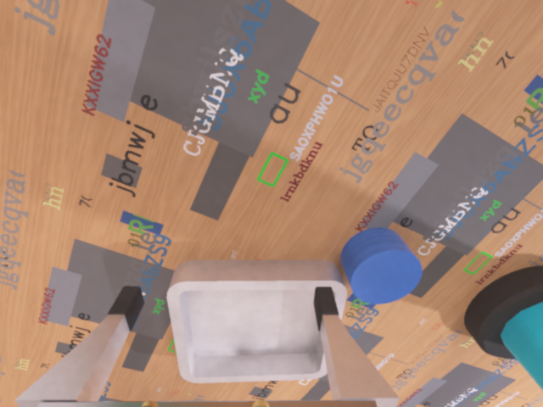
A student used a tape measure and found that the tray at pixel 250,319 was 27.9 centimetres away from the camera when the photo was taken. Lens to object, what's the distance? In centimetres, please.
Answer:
27.9 centimetres
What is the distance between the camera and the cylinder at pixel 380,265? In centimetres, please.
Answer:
22 centimetres
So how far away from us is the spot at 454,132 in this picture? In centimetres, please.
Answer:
20.5 centimetres
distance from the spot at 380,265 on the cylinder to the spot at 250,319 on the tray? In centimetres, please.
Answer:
13.5 centimetres
